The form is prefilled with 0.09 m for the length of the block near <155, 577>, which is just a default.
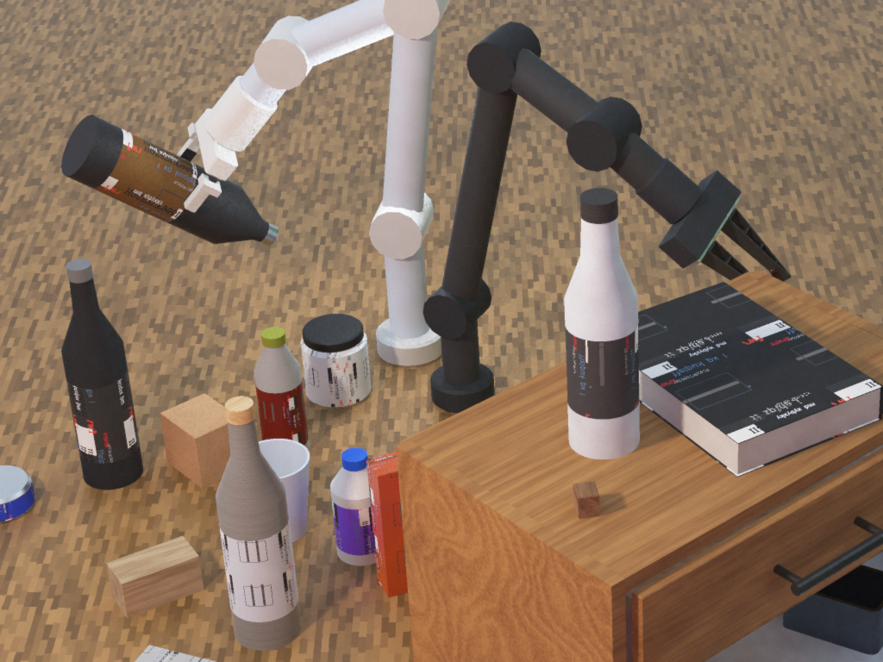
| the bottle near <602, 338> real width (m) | 0.06 |
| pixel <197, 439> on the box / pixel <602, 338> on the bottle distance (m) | 0.98 |
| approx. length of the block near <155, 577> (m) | 0.11 |
